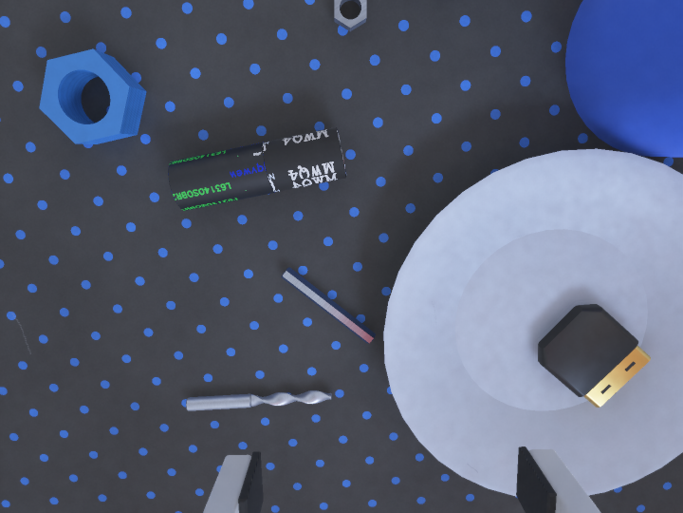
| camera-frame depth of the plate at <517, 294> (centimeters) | 22 |
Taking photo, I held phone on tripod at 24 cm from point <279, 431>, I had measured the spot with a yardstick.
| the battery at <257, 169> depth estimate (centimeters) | 19 |
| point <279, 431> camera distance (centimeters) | 24 |
